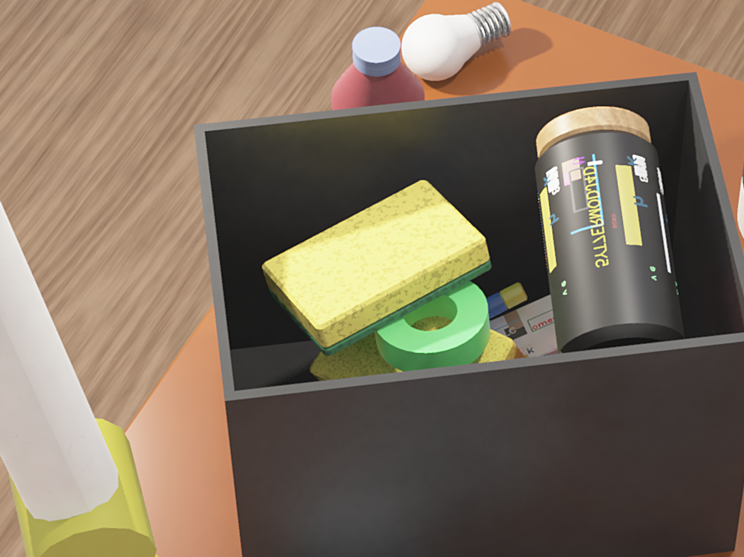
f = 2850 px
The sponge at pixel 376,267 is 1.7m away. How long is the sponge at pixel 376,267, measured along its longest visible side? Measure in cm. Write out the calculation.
Distance from the camera ≈ 170.0 cm (your figure)
Edge pixels: (288, 314), (465, 218)
Size in the image = √((465 - 288)² + (314 - 218)²) = 201 px
True size = distance from the camera · size in the image / focal length = 170.0 · 201 / 2850 = 12.0 cm
